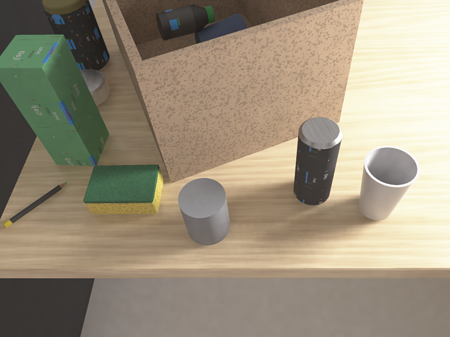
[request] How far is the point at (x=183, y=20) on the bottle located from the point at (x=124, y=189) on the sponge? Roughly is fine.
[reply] 34 cm.
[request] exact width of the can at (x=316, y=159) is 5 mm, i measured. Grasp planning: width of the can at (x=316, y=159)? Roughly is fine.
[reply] Roughly 5 cm. The 5 mm figure must have the wrong number or unit.
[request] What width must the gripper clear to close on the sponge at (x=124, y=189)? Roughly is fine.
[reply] 7 cm.
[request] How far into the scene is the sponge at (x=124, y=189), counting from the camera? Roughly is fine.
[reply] 57 cm.
